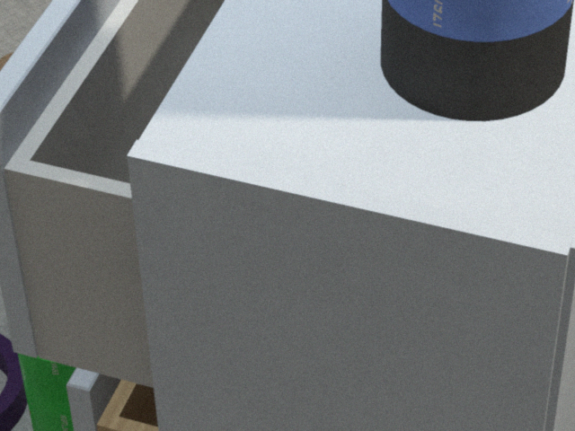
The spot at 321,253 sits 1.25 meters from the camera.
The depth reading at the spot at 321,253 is 1.25 meters.
